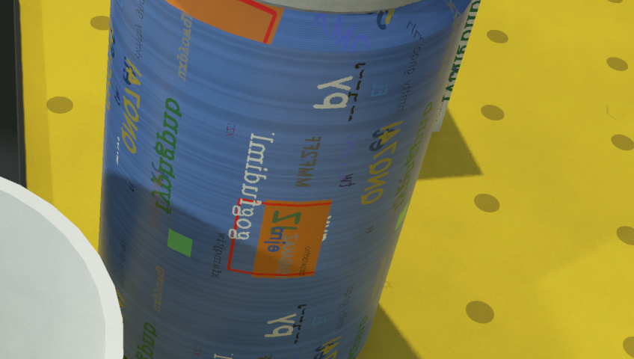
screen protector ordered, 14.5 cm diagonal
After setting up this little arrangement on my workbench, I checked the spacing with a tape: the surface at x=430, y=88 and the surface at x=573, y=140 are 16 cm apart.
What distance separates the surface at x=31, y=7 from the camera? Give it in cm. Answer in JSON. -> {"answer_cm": 36.8}
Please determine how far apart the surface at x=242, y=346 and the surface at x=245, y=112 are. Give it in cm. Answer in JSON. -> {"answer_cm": 6.6}
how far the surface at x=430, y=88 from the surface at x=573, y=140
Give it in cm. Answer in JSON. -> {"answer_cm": 16}
